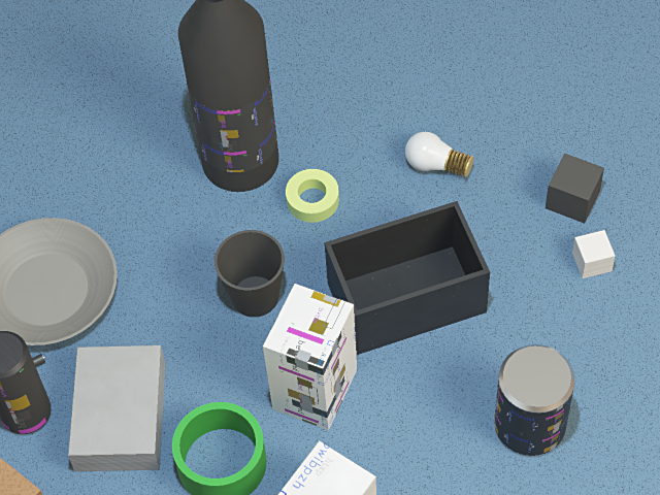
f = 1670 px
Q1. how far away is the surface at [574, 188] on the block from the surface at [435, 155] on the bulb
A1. Approximately 0.16 m.

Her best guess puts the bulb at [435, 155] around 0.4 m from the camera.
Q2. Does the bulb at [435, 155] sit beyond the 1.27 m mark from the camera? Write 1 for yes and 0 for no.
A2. 1

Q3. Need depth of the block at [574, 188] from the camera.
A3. That's 1.81 m.

